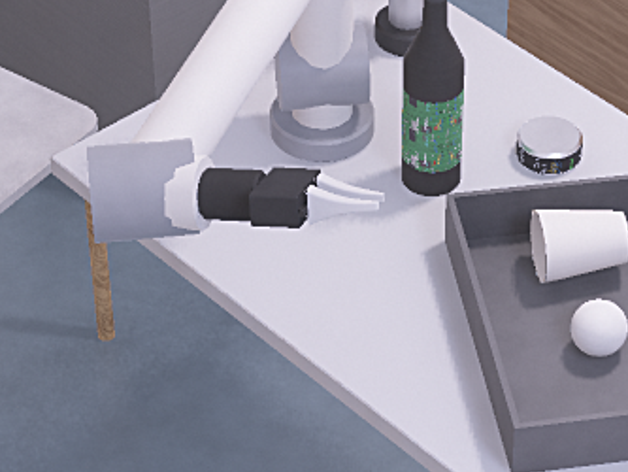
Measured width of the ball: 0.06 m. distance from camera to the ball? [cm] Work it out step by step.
Actual size ≈ 6.0 cm (from the question)
Edges: (572, 328), (627, 328)
Apparent size = 627 - 572 = 55 px
Focal length ≈ 2390 px
Distance from the camera = focal length × actual size / apparent size = 2390 × 6.0 / 55 = 260.7 cm
